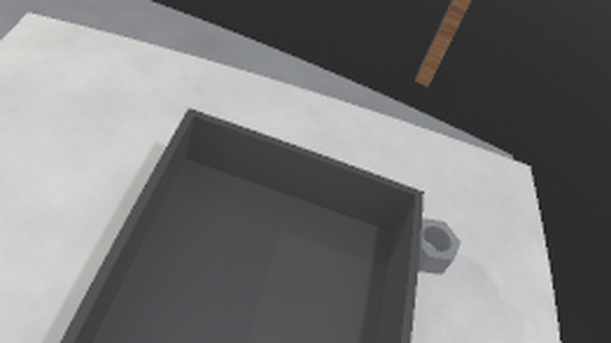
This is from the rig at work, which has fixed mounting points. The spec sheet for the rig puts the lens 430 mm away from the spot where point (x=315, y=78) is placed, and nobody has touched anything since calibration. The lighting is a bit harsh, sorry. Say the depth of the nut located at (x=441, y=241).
The nut located at (x=441, y=241) sits 337 mm from the camera.
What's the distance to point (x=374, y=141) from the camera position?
The depth of point (x=374, y=141) is 395 mm.
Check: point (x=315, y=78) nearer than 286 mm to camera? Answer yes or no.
No
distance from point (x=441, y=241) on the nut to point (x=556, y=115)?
A string stretched from point (x=441, y=241) on the nut to point (x=556, y=115) would measure 1546 mm.
